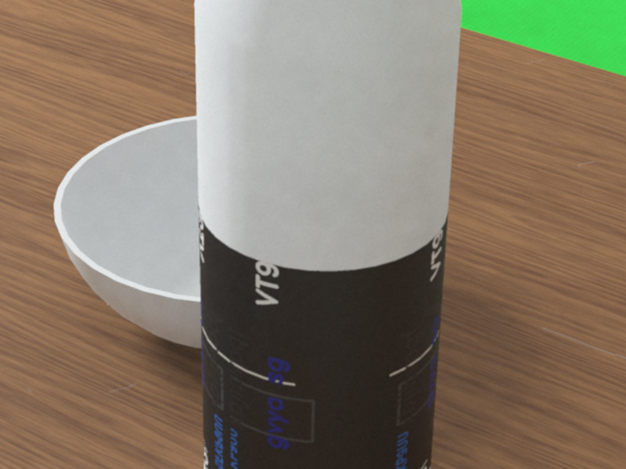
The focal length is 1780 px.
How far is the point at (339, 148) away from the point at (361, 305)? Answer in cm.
about 6.2 centimetres
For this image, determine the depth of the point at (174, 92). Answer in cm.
about 102.2 centimetres
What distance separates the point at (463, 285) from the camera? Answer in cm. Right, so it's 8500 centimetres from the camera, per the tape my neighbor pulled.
About 86.1 centimetres, going by the photo. Is 8500 centimetres a typo?
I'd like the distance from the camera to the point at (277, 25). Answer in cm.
about 55.1 centimetres
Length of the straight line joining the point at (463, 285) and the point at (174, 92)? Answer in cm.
about 24.7 centimetres
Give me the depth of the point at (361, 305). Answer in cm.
about 60 centimetres
